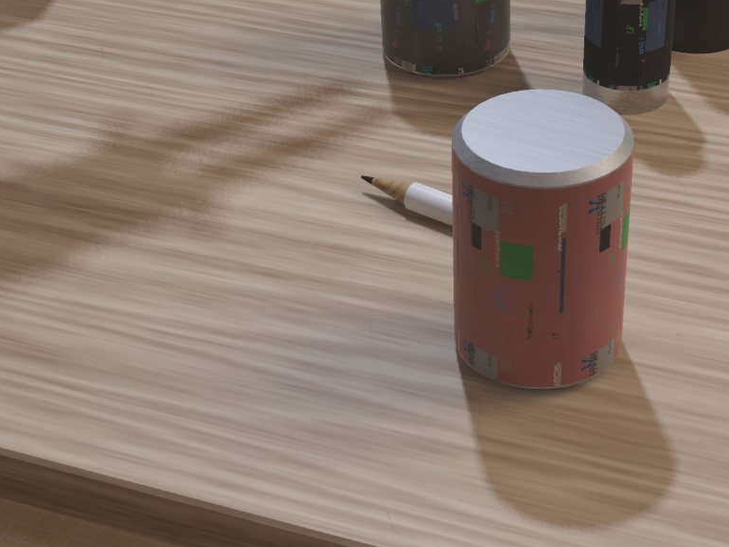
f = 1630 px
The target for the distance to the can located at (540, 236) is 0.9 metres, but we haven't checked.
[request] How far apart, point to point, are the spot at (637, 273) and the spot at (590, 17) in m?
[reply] 0.17
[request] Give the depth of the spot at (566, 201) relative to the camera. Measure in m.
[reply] 0.637
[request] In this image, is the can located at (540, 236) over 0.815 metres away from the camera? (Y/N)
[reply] N
